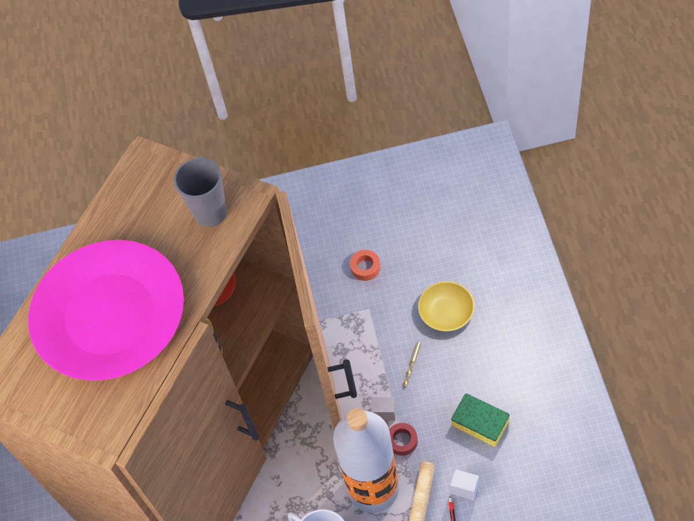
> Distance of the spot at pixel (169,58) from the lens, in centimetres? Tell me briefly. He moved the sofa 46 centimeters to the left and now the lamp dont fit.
Looks like 361 centimeters.
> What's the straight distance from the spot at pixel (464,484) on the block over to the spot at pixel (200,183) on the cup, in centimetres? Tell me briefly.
Just about 69 centimeters.
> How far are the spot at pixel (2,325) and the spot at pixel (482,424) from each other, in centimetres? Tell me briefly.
Roughly 93 centimeters in a straight line.
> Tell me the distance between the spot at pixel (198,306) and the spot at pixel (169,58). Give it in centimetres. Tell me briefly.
I get 210 centimeters.
